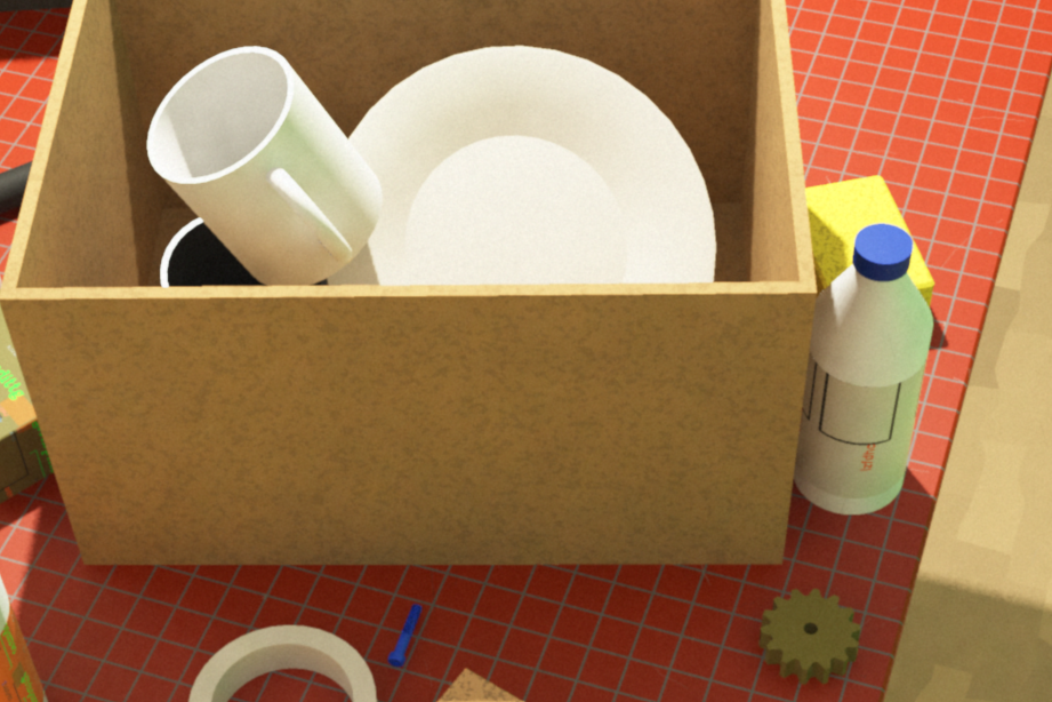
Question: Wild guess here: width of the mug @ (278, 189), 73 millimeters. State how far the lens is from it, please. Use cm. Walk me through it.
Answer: Actual size ≈ 8.5 cm
Opposite edges: (202, 220), (331, 119)
Apparent size = sqrt((331 - 202)^2 + (220 - 119)^2) = 164 px
Focal length ≈ 2000 px
Depth = focal length * actual size / apparent size = 2000 * 8.5 / 164 = 103.7 cm
